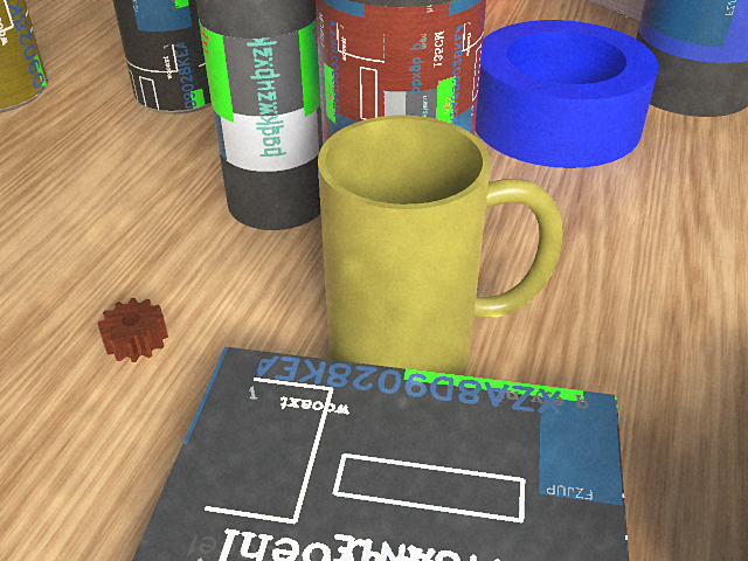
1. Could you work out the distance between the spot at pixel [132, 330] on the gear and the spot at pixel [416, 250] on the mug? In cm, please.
About 15.5 centimeters.
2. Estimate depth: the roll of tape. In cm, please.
About 47.5 centimeters.
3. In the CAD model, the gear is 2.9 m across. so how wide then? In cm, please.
I think there's been a mix-up: it looks like 2.9 centimeters, not 2.9 m.
